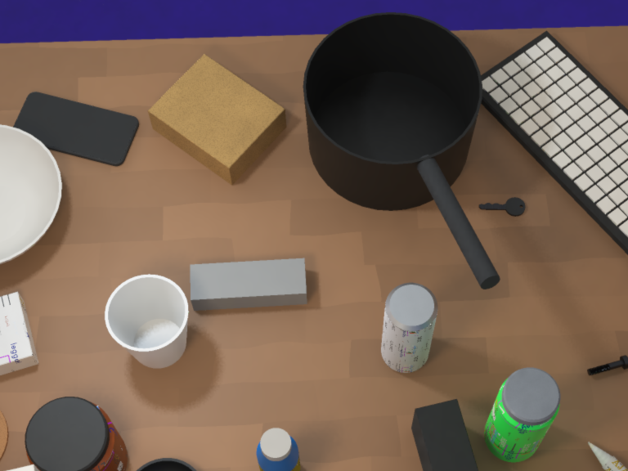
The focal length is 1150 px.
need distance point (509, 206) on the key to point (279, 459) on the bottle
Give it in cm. 43
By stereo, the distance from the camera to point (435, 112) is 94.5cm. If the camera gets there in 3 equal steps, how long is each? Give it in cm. 31.5
